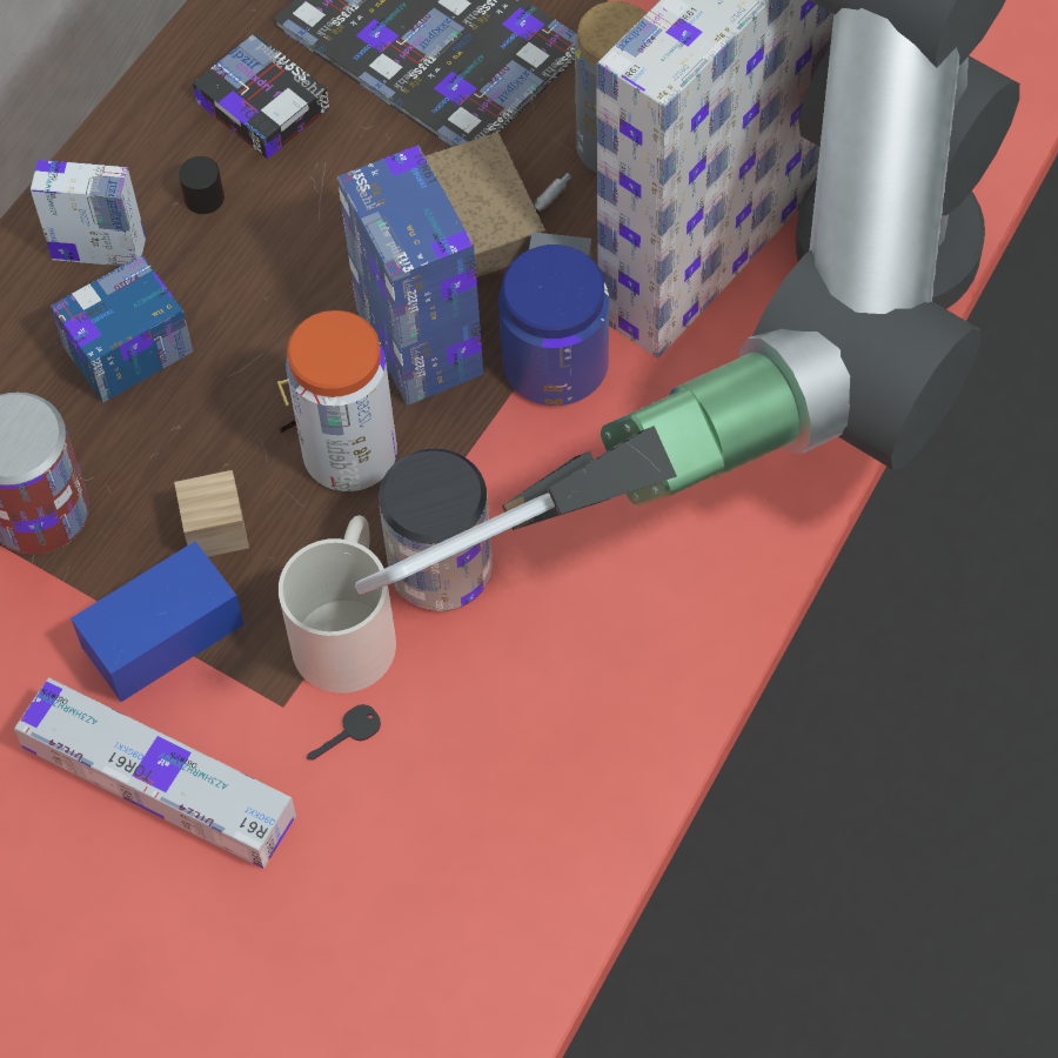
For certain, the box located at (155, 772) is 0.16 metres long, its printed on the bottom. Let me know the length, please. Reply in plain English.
It's 0.16 metres long.

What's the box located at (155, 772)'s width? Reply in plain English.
0.04 metres wide.

